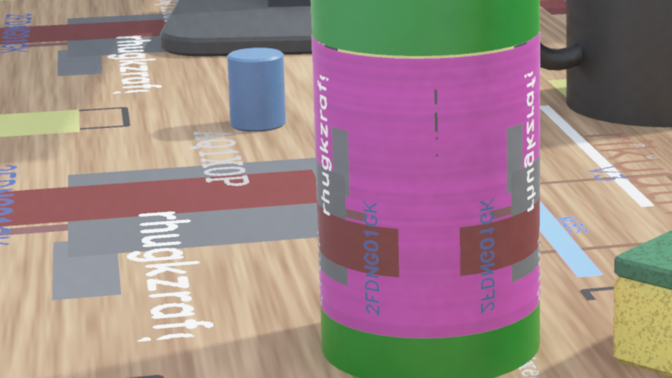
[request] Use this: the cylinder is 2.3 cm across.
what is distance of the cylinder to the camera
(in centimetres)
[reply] 74.7 cm
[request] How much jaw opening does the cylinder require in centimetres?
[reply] 2.3 cm
